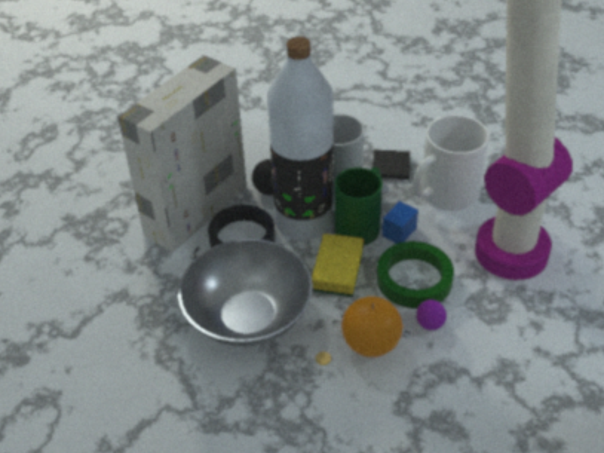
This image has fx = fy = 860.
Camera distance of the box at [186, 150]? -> The camera is 46.1 inches from the box at [186, 150].
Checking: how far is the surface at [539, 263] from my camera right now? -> About 46.4 inches from the camera.
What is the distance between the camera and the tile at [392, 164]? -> Roughly 53.6 inches from the viewpoint.
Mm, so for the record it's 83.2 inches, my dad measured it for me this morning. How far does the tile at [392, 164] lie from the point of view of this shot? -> According to the information above, 83.2 inches.
